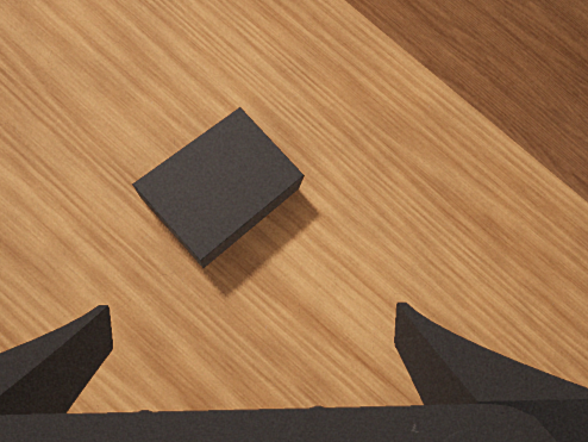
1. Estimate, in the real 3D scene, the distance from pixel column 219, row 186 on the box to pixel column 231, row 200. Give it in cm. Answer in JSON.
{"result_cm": 1.2}
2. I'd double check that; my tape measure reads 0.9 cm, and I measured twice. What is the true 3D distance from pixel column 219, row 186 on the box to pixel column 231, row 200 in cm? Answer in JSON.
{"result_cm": 0.9}
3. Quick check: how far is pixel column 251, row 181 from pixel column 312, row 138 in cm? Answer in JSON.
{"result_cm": 5.3}
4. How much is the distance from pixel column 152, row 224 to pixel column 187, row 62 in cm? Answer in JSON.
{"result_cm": 9.6}
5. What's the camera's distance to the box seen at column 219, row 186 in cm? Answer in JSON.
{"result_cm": 19.7}
